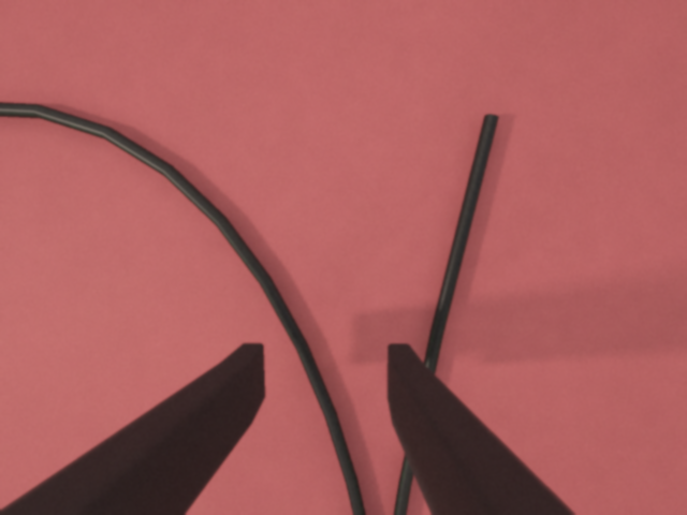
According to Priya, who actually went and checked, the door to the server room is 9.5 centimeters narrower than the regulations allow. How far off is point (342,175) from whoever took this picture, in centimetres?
13.7 centimeters

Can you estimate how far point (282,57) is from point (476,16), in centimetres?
7.5 centimeters

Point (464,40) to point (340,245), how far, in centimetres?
9.2 centimeters

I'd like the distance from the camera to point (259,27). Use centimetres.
13.4 centimeters

